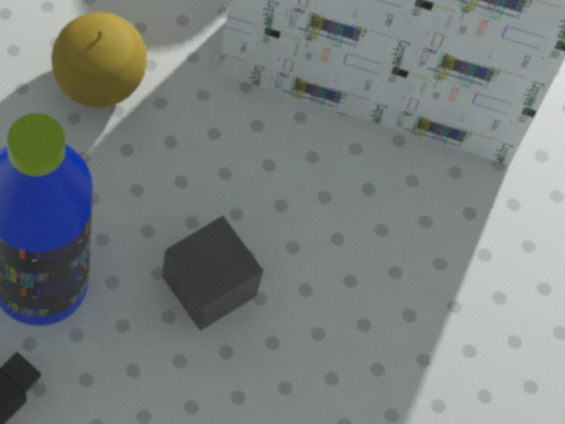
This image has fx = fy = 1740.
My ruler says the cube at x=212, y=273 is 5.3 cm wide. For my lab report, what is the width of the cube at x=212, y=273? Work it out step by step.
Physical span: about 5.3 cm (given)
No estimate is needed, so the answer is 5.3 cm.
